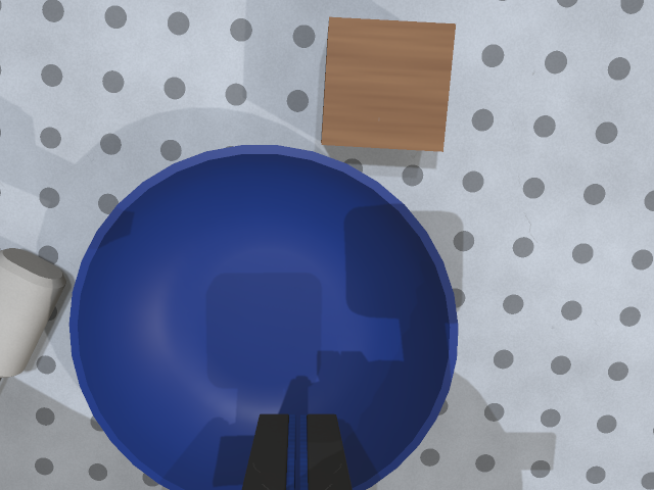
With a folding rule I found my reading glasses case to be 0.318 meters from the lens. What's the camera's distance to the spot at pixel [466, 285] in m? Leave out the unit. 0.244
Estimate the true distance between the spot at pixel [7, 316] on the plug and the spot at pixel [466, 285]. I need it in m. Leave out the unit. 0.177
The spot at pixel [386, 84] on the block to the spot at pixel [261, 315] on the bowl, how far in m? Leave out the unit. 0.104
